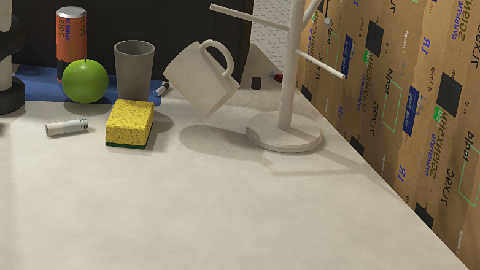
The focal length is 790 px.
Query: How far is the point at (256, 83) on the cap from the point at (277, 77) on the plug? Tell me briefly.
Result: Around 5.9 centimetres, point to point.
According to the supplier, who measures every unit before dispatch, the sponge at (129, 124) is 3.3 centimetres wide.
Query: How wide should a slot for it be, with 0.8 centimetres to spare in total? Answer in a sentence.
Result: It works out to 4.1 centimetres.
